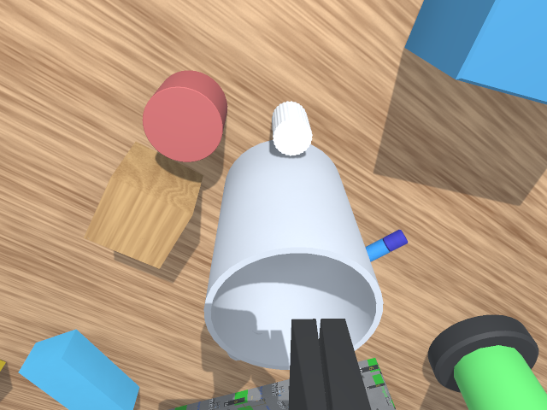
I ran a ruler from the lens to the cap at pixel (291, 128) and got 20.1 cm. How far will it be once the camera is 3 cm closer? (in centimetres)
17.1

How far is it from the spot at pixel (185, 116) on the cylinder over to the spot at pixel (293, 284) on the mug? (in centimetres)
11.8

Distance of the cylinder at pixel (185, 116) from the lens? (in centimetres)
19.2

